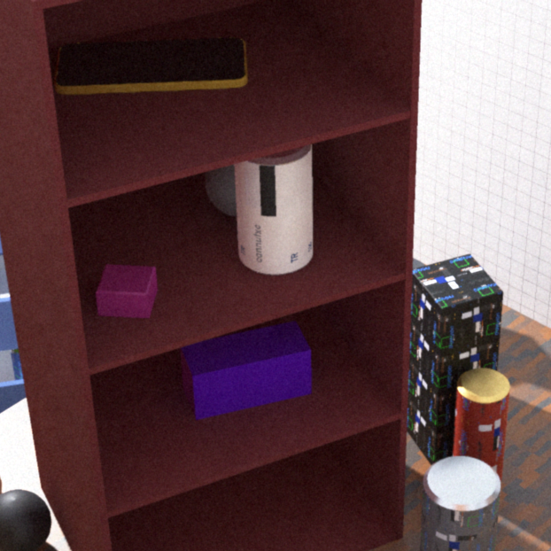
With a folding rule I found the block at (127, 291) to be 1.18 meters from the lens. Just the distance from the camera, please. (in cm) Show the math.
Depth = 118.0 cm (given)
Answer: 118.0 cm
